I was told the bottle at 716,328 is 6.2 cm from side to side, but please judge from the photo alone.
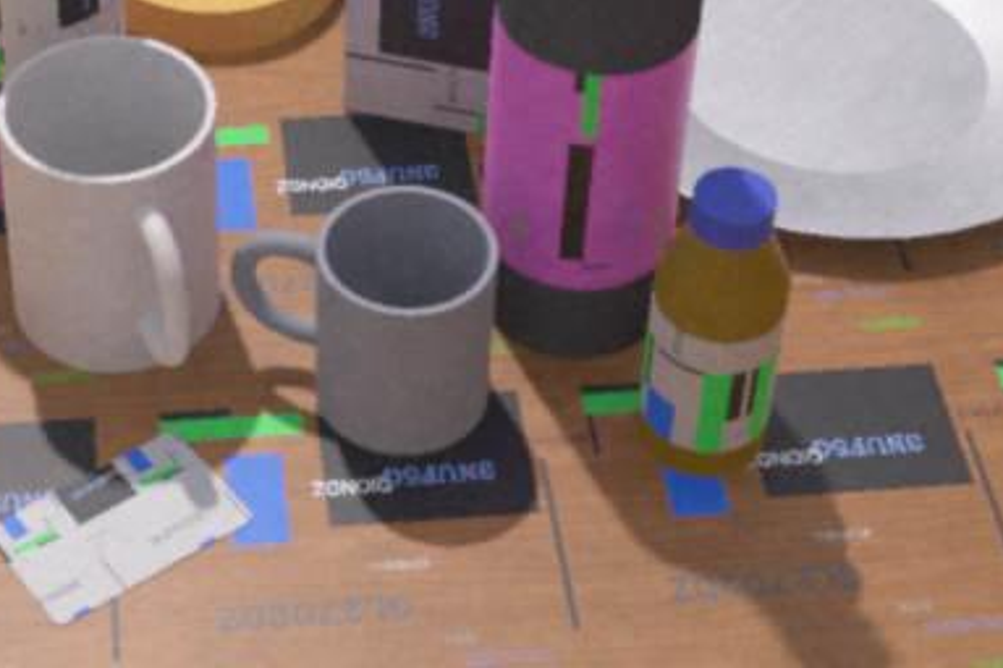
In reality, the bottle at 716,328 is 4.7 cm wide.
